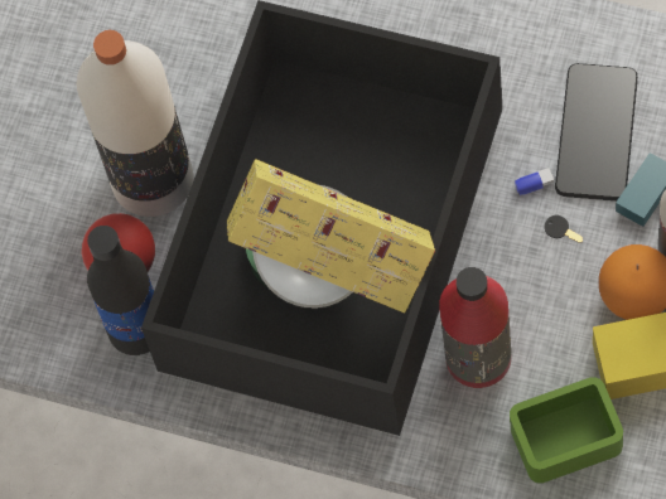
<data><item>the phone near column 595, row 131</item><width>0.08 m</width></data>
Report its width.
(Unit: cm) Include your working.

True span = 8.0 cm (given)
No estimate is needed, so the answer is 8.0 cm.
